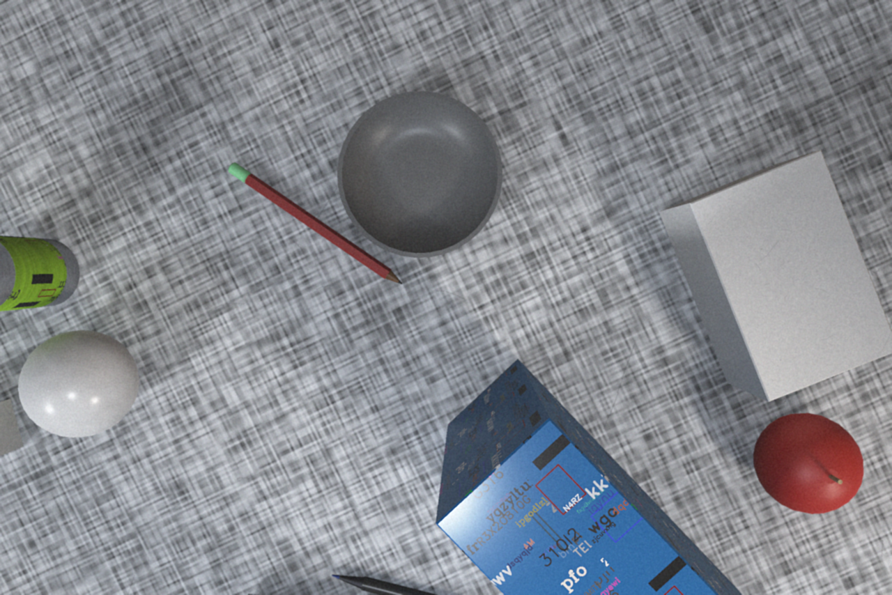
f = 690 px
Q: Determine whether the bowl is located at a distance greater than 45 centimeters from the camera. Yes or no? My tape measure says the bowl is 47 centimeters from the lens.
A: Yes.
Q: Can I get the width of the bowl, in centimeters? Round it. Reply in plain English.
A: 11 centimeters wide.
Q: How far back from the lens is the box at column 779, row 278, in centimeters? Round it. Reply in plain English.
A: Depth: 40 centimeters.
